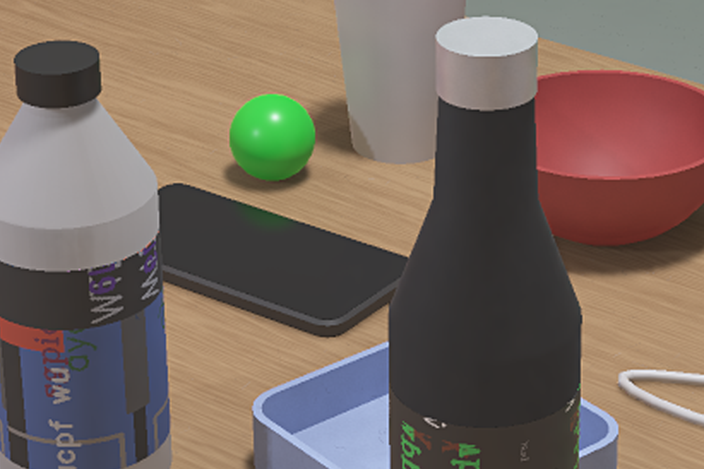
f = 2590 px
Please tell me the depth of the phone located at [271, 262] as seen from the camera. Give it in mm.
1107
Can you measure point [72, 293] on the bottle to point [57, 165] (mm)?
47
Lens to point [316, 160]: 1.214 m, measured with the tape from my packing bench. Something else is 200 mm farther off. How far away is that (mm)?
1414
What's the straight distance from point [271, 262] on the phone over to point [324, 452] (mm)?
145
